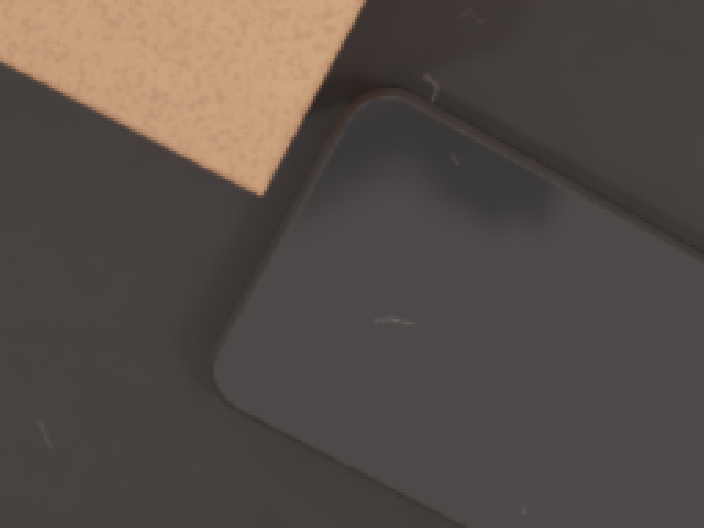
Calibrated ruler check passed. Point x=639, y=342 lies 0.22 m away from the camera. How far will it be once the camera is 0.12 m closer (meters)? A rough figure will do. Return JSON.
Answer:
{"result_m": 0.1}
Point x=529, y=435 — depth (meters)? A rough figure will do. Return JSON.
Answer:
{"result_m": 0.23}
